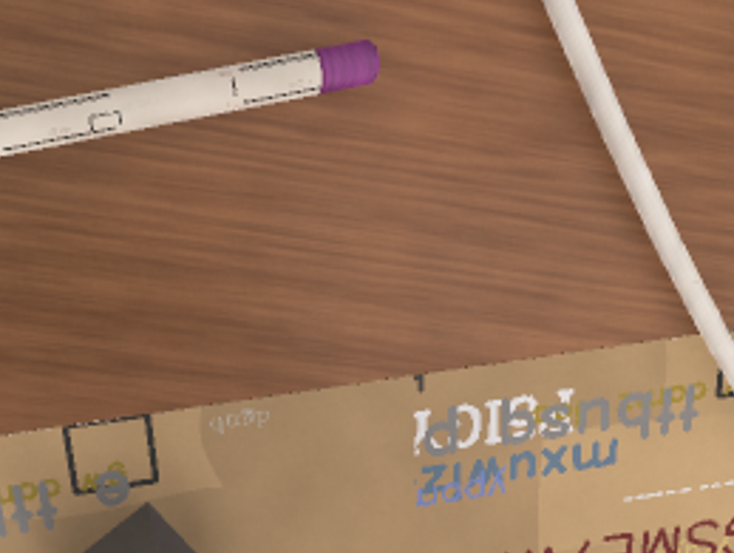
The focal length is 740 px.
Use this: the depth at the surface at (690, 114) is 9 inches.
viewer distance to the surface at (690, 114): 9 inches
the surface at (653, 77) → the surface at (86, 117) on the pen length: 6 inches
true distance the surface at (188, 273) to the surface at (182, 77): 2 inches
